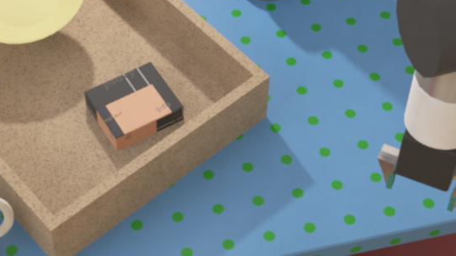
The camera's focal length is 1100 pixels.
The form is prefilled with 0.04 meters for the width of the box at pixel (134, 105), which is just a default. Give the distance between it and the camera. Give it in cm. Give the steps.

Physical size: about 9.1 cm
Edge pixels: (98, 122), (169, 88)
Apparent size = sqrt((169 - 98)^2 + (122 - 88)^2) = 79 px
Distance = focal length * physical size / apparent size = 1100 * 9.1 / 79 = 126.7 cm
